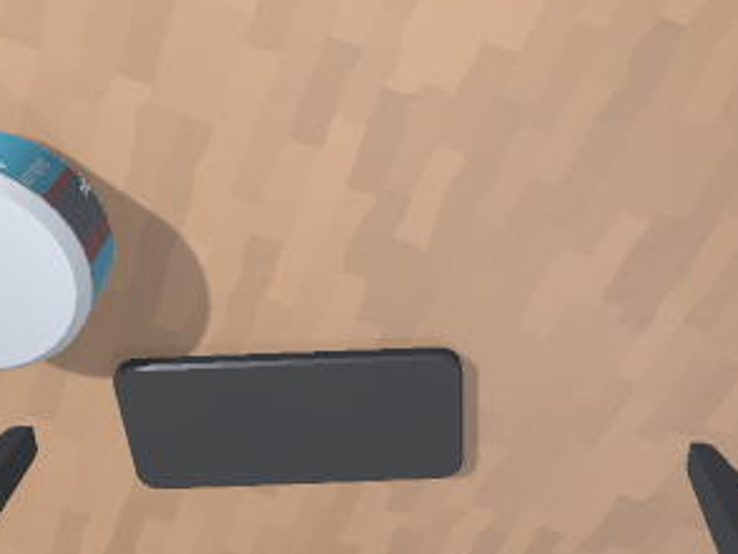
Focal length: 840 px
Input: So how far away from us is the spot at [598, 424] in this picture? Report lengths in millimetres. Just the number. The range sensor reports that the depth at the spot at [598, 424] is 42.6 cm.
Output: 426
